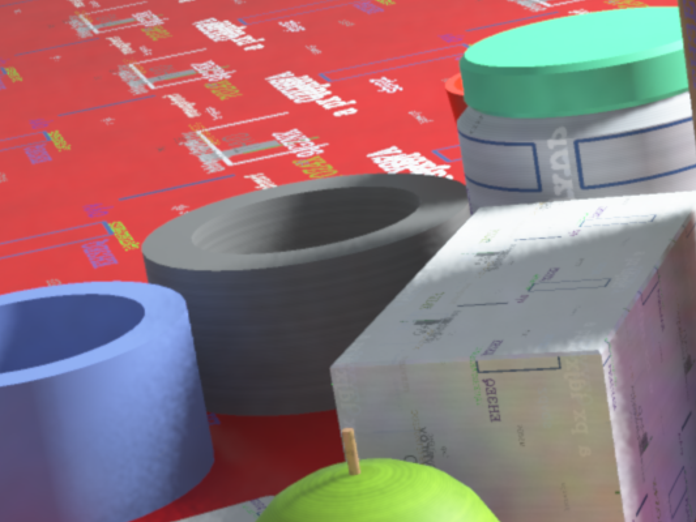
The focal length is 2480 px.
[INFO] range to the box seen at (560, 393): 56.2 cm.
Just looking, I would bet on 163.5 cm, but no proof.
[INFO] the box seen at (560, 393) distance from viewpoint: 56.2 cm.
